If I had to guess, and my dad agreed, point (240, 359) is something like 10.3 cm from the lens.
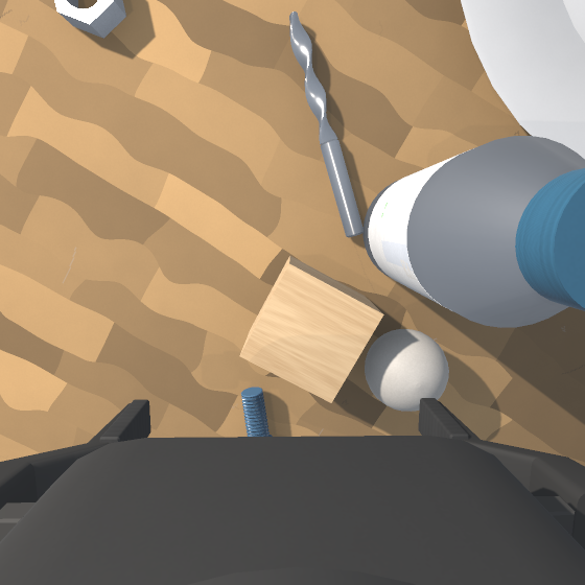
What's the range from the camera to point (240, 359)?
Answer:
About 21.6 cm
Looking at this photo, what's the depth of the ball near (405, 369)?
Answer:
About 17.7 cm
